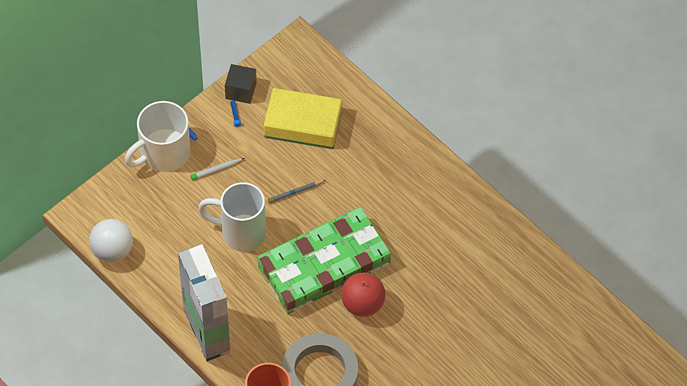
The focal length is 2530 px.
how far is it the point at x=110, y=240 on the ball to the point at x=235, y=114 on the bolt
0.32 m.
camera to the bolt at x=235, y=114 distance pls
4.01 m.
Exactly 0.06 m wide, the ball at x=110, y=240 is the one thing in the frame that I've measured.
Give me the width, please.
0.06 m.
